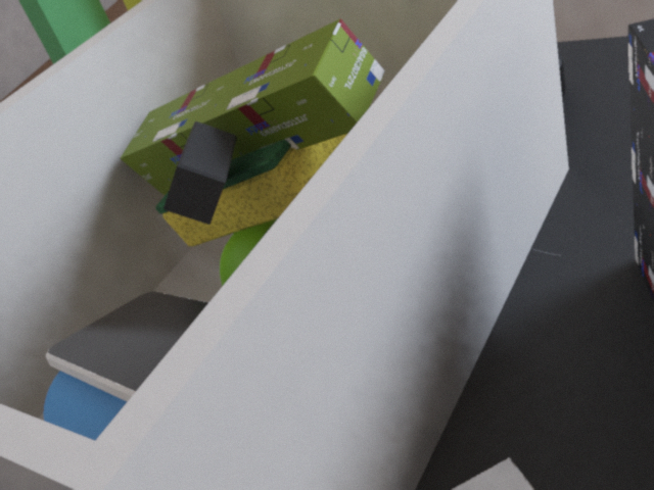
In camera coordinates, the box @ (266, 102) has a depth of 39 cm.
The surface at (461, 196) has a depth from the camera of 36.2 cm.
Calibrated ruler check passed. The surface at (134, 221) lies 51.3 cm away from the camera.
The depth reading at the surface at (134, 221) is 51.3 cm.
